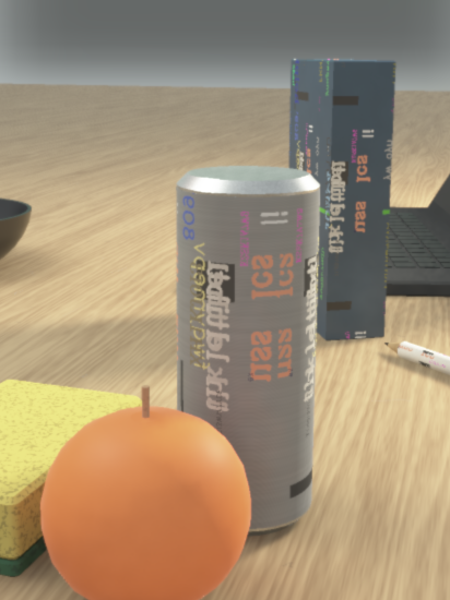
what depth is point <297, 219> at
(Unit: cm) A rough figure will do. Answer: 33
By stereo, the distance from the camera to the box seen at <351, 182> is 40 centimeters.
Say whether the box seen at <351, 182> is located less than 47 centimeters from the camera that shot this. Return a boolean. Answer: true
